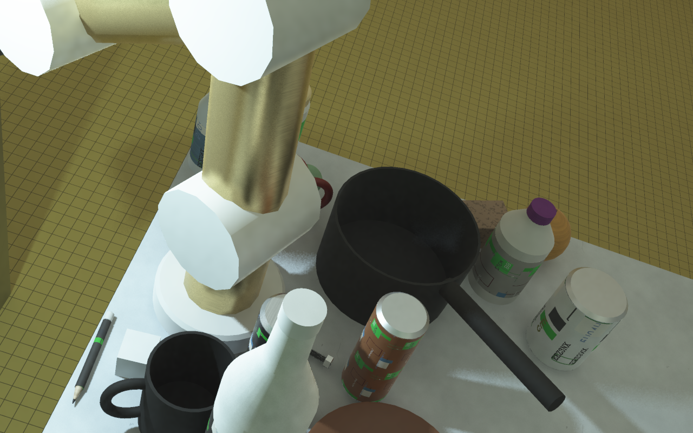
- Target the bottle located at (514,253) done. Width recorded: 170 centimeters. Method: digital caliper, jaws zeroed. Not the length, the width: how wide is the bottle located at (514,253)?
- That 170 centimeters doesn't fit this picture. I'd estimate 6.5 centimeters.
